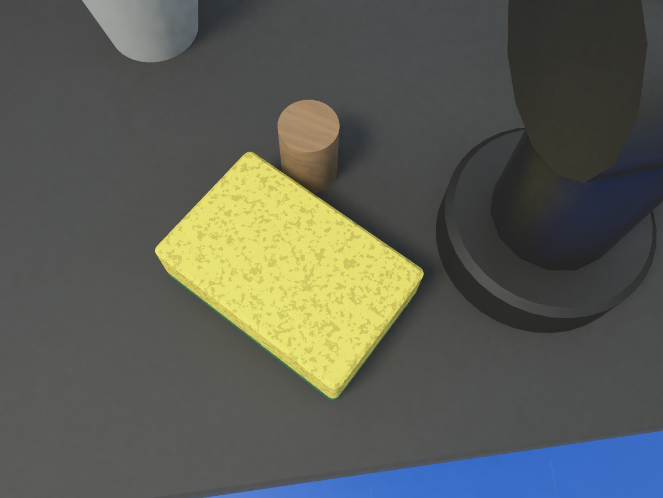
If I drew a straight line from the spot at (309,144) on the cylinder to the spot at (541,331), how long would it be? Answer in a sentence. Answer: Taking depth into account, the spot at (309,144) on the cylinder and the spot at (541,331) are 15.4 cm apart.
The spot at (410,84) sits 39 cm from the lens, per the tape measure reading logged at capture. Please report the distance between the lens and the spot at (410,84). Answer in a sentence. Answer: The camera sees the spot at (410,84) at a depth of 39 cm.
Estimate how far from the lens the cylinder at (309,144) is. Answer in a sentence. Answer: The distance between the lens and the cylinder at (309,144) is 32 cm.
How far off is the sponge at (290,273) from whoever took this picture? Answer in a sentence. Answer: Along the camera's viewing axis, the sponge at (290,273) is 30.4 cm out.
